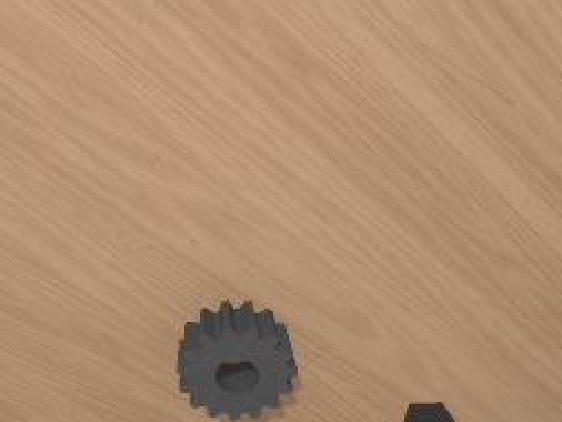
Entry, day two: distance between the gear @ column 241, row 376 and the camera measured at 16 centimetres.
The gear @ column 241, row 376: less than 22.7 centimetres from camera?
yes

